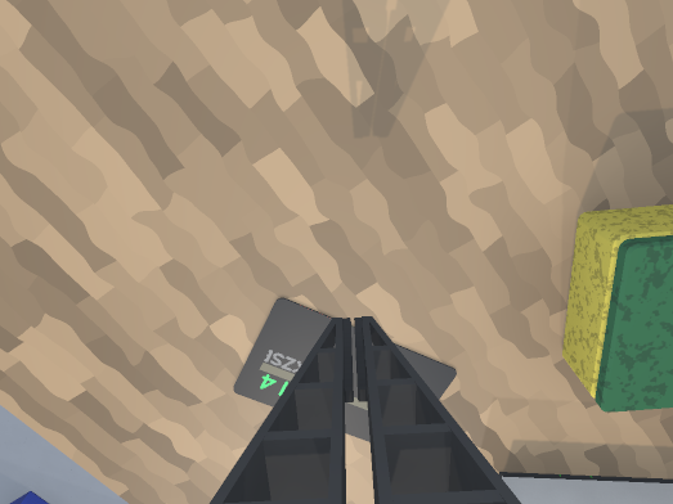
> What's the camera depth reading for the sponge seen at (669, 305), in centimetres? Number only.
13.8
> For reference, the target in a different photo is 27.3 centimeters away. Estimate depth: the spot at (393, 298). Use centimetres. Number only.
17.8
